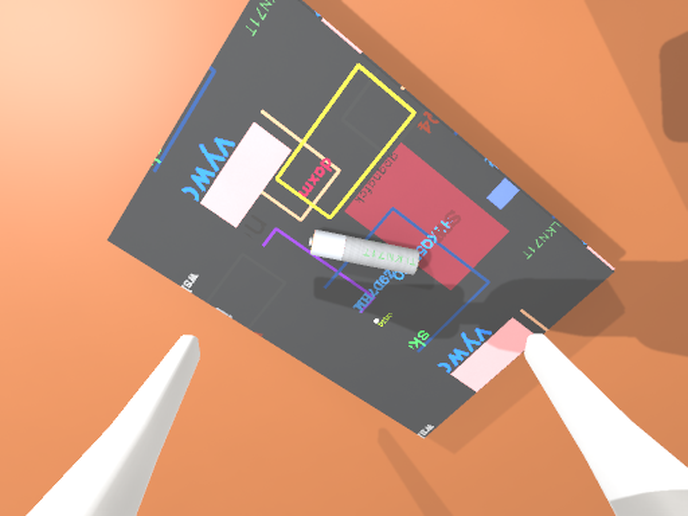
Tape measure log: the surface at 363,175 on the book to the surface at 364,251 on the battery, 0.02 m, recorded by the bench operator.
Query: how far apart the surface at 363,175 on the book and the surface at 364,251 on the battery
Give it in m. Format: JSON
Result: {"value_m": 0.02}
